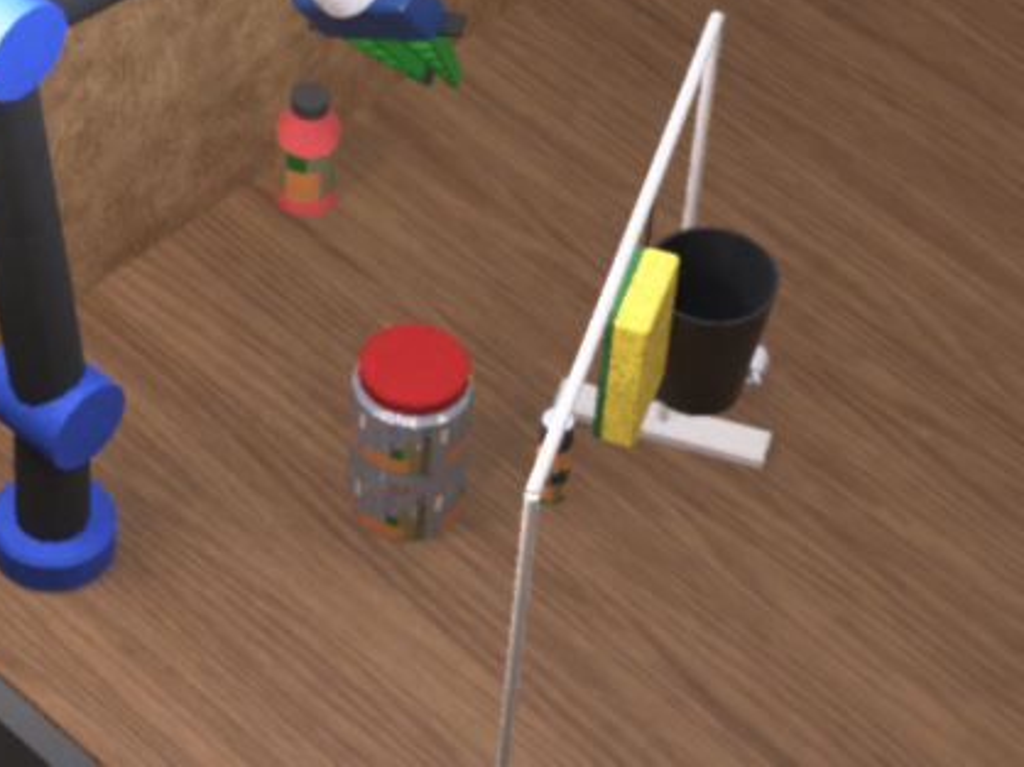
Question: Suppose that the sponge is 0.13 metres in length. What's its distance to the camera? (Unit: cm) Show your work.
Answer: True span ≈ 13.0 cm (your figure)
Opposite edges: (621, 443), (647, 251)
Apparent span = √((647 − 621)² + (443 − 251)²) = 194 px
Focal length ≈ 4480 px
Depth = focal length × true span / apparent span = 4480 × 13.0 / 194 = 300.2 cm
